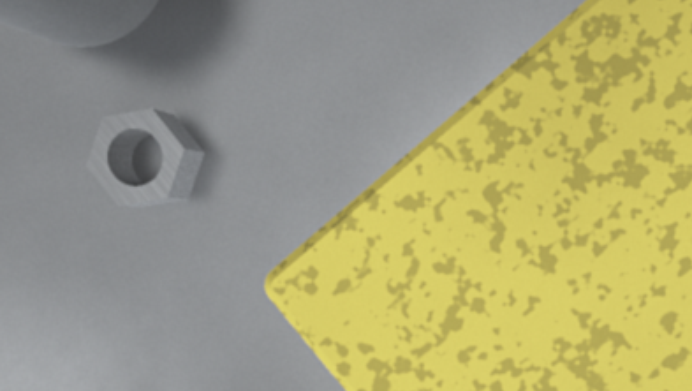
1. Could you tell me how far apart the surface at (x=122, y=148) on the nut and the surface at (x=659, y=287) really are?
About 121 mm.
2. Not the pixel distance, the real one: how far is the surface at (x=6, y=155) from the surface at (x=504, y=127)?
About 121 mm.
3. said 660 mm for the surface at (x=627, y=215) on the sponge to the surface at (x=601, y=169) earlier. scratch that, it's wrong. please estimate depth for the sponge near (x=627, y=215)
About 137 mm.
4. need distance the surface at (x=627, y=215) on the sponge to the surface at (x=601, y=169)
About 9 mm.
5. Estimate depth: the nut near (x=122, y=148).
About 192 mm.
